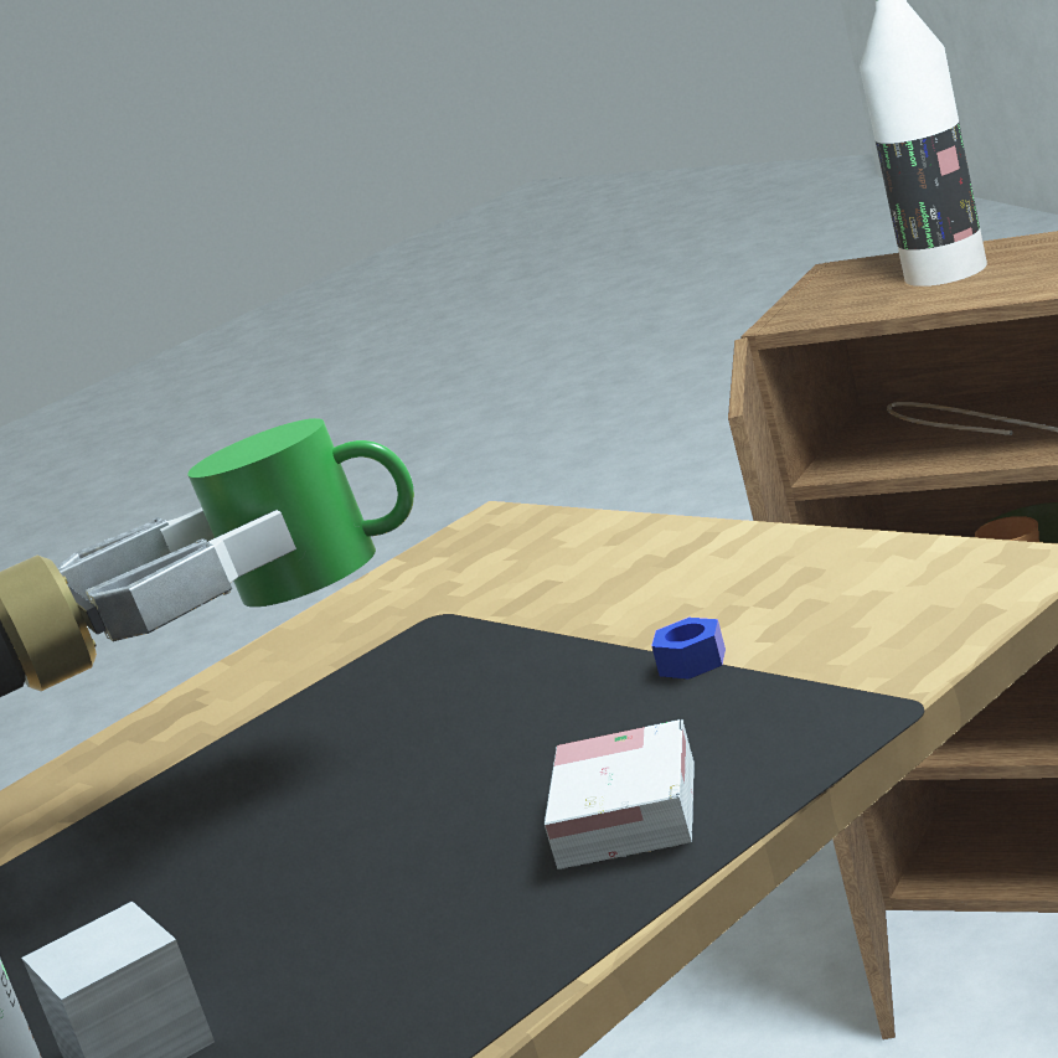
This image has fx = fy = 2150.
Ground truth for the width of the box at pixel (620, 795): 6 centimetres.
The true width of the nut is 3 centimetres.
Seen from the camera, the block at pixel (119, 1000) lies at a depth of 79 centimetres.
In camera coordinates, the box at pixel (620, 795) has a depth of 87 centimetres.
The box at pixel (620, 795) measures 6 centimetres across.
